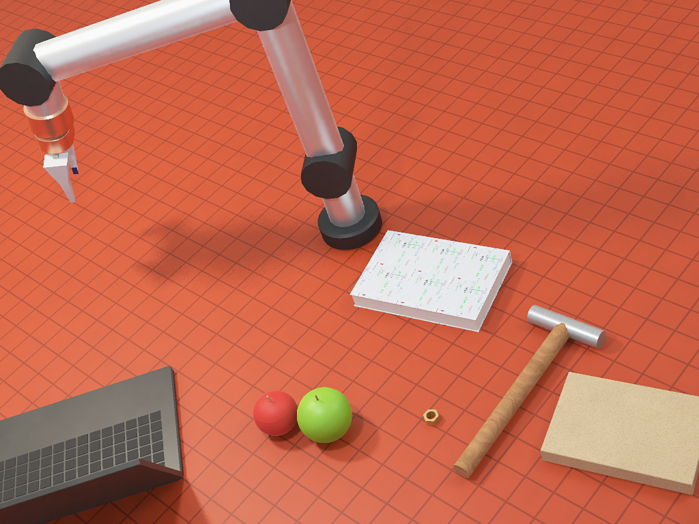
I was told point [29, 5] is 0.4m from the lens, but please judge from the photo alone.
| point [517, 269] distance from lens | 1.6m |
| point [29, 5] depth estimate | 2.6m |
